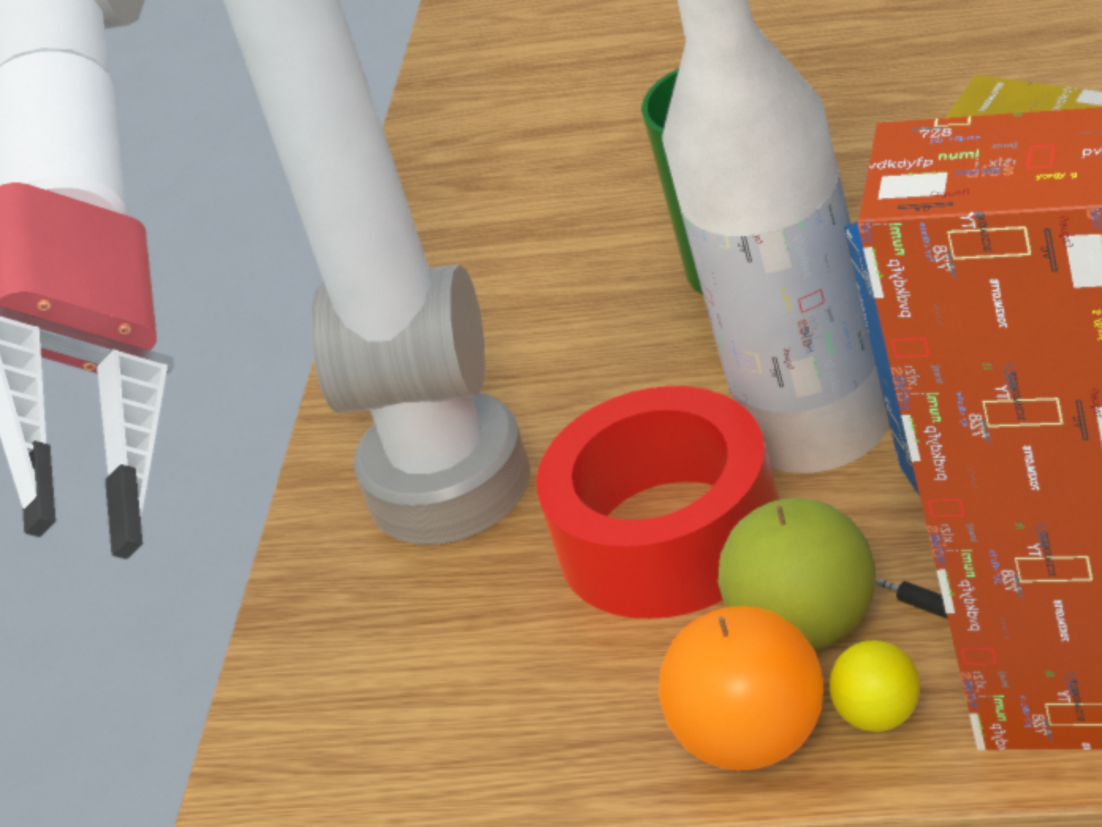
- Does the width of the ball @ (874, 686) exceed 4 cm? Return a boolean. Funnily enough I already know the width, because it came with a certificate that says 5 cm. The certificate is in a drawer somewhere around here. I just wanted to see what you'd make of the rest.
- true
